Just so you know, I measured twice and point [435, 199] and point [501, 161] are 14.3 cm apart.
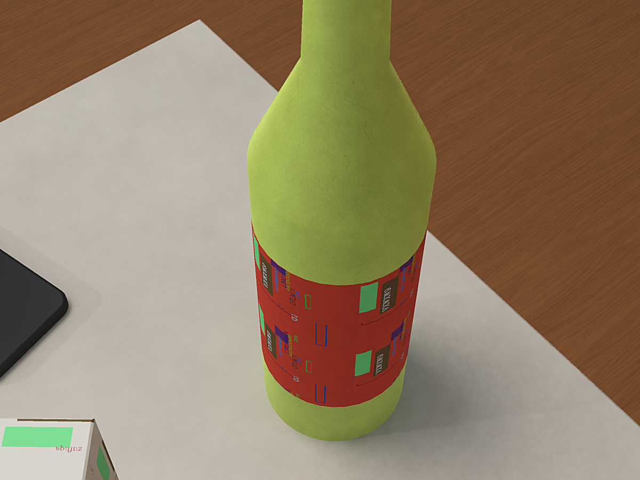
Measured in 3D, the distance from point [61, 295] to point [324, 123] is 27.2 cm.
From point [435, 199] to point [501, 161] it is 14.3 cm.
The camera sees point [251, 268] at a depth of 59.5 cm.
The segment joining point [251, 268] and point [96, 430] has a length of 26.2 cm.
